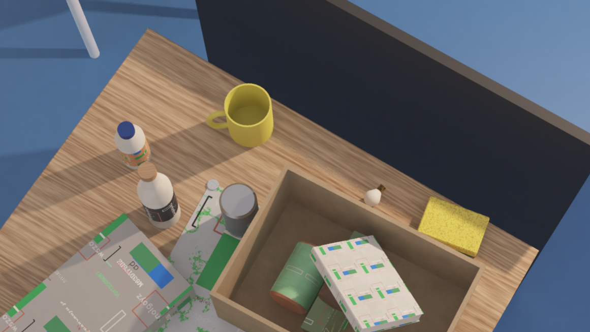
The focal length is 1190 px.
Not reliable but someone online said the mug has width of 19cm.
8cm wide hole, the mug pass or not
No
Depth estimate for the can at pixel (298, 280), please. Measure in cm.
Approximately 207cm
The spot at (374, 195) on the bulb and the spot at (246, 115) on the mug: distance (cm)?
Approximately 29cm
